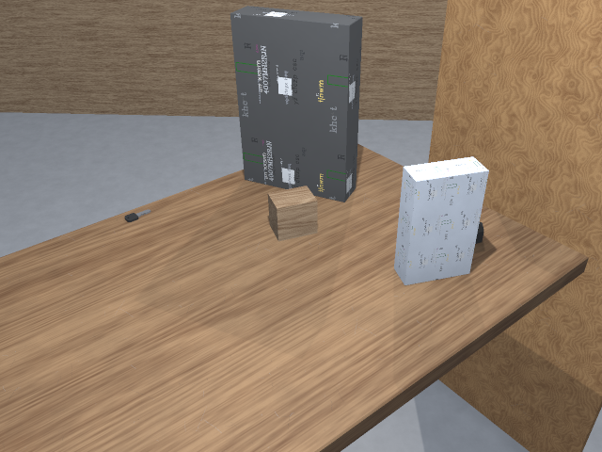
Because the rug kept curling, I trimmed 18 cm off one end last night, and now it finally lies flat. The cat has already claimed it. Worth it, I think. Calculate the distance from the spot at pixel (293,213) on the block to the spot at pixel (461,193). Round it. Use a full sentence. The 3D distance between the spot at pixel (293,213) on the block and the spot at pixel (461,193) comes to 25 cm.
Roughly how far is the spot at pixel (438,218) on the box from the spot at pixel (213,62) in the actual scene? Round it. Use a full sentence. The Euclidean distance from the spot at pixel (438,218) on the box to the spot at pixel (213,62) measures 281 cm.
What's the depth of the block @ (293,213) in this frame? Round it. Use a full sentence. Seen from the camera, the block @ (293,213) lies at a depth of 83 cm.
